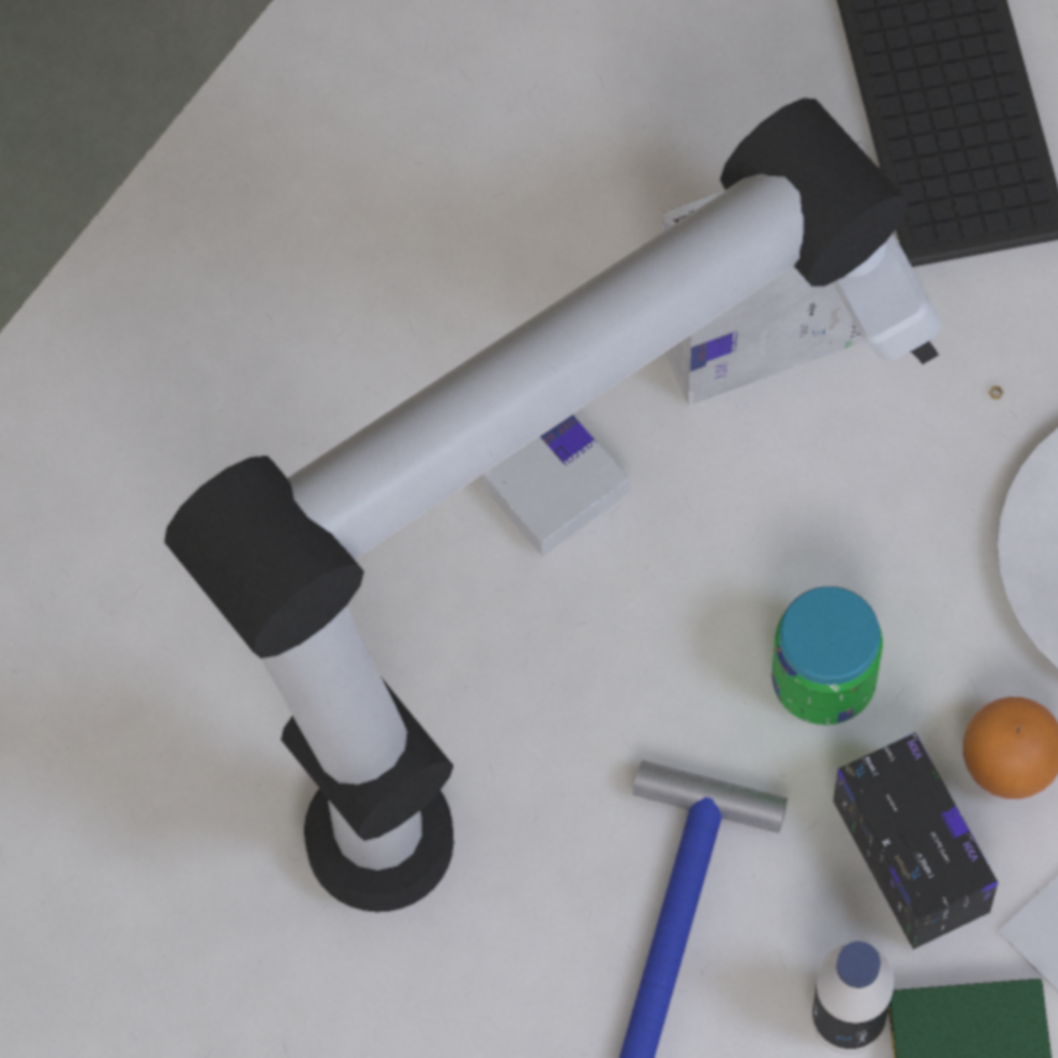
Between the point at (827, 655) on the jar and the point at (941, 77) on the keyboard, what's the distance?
0.53 m
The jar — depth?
3.2 m
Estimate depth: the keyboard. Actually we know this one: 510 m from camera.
About 3.47 m, going by the photo. Is 510 m a typo?
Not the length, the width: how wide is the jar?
0.08 m
